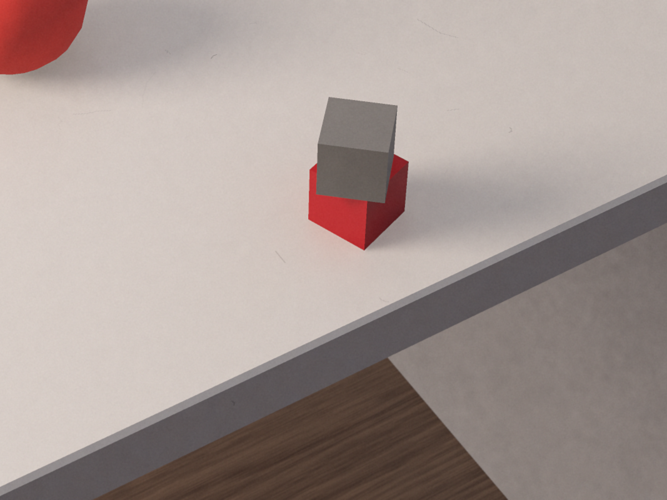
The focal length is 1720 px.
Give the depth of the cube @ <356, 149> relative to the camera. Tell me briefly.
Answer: Maybe 613mm.
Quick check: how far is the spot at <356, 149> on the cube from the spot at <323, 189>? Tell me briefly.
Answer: Looks like 25mm.
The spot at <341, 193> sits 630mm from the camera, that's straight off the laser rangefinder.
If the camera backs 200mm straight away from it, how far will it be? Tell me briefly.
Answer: It works out to 830mm.
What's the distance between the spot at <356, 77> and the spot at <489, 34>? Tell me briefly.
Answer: It comes to 65mm.
